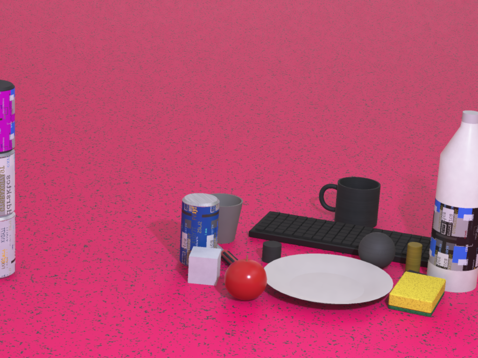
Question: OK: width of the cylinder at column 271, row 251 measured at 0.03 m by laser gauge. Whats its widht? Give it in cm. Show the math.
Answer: Real size = 3.0 cm (your figure)
No estimate is needed, so the answer is 3.0 cm.
